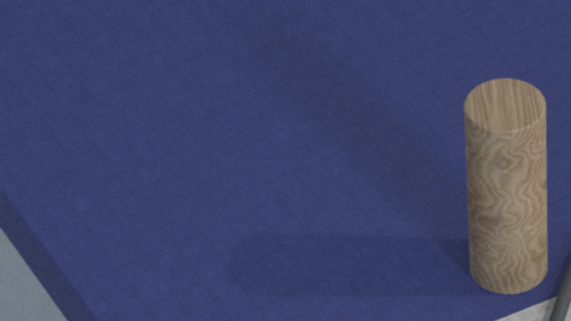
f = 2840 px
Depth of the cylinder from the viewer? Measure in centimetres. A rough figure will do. around 112cm
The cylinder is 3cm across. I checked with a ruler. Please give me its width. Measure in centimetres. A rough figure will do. 3cm
